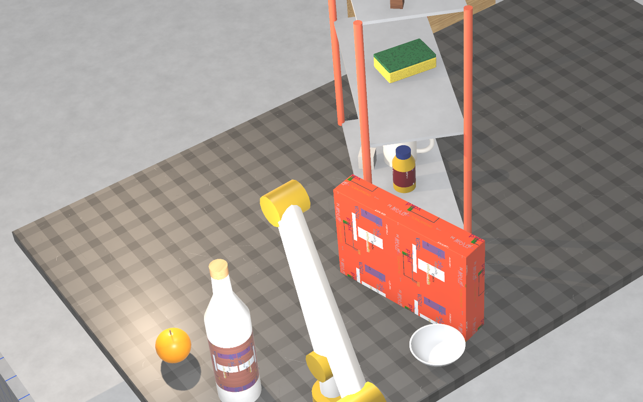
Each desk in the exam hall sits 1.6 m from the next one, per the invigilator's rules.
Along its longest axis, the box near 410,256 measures 0.3 m.
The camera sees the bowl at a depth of 2.3 m.
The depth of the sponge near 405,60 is 2.5 m.
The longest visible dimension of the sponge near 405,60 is 0.1 m.
